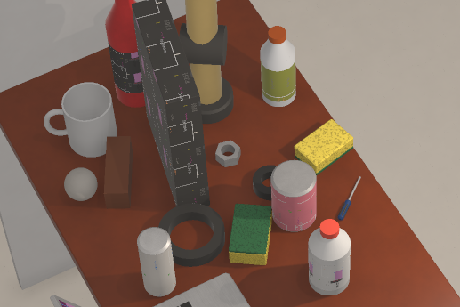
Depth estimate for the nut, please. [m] The camera is separated from the nut by 2.81 m.
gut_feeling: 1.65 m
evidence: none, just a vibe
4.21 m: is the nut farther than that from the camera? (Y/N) N
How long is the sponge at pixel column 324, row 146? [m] The true length of the sponge at pixel column 324, row 146, not its pixel size, is 0.09 m.
